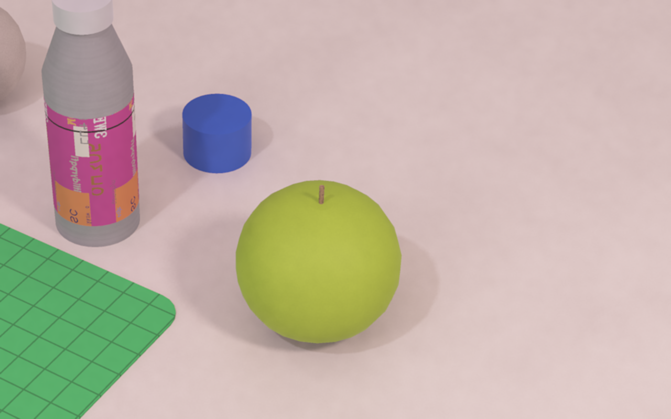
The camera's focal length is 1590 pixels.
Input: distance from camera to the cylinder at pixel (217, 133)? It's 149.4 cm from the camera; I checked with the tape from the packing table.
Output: 149.4 cm
